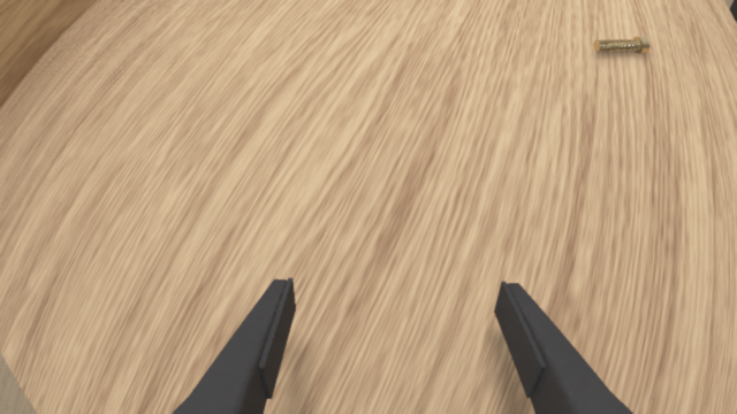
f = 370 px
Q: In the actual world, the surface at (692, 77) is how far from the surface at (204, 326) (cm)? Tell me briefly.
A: 34.2 cm or so.
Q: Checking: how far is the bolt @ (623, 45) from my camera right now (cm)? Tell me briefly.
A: 19.2 cm from the camera.
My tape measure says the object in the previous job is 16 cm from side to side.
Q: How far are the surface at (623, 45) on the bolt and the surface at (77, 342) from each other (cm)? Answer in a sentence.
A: I'd say 38.9 cm.
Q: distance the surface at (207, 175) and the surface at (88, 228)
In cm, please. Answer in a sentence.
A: I get 9.9 cm.
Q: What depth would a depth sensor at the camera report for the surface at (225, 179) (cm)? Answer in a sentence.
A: The depth is 19.5 cm.
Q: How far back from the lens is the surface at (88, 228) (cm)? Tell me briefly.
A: Around 19.8 cm.
